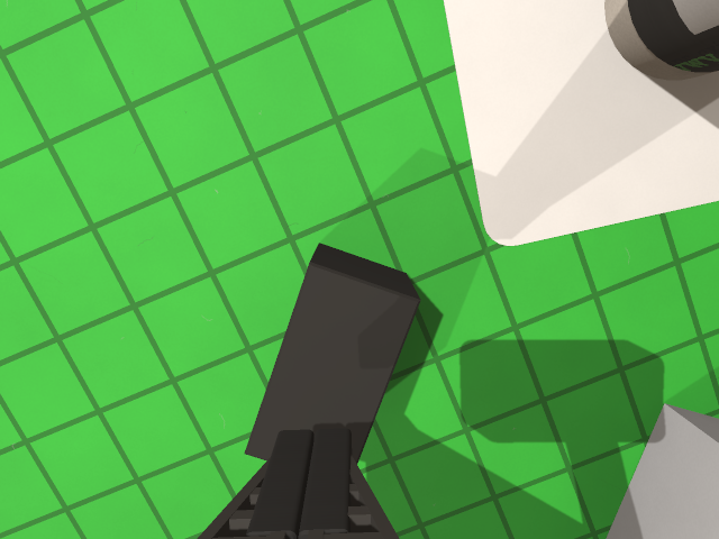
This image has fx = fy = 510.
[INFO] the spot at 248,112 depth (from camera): 7 in
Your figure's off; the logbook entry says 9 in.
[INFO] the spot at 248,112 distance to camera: 9 in
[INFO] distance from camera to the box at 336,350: 8 in
